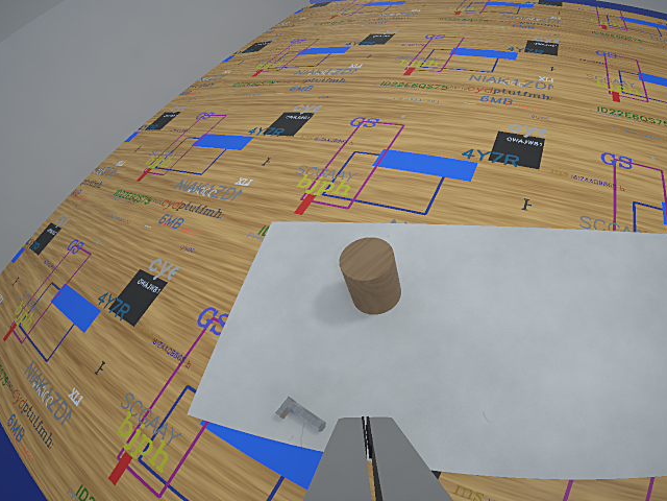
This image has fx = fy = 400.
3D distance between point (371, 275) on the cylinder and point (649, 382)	21.4 centimeters.
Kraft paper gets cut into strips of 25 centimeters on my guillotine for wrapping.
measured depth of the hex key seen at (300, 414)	25.7 centimeters.
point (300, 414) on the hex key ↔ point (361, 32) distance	72.9 centimeters.
